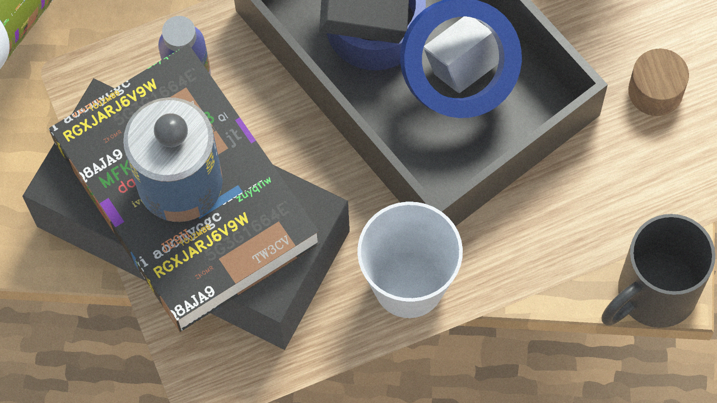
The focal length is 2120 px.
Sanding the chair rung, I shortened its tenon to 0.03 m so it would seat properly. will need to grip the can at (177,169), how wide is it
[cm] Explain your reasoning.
Depth: about 173.4 cm
Edge pixels: (131, 171), (215, 147)
Span in the image = sqrt((215 - 131)^2 + (171 - 147)^2) = 87 px
Real span = depth * span in the image / focal length = 173.4 * 87 / 2120 = 7.1 cm
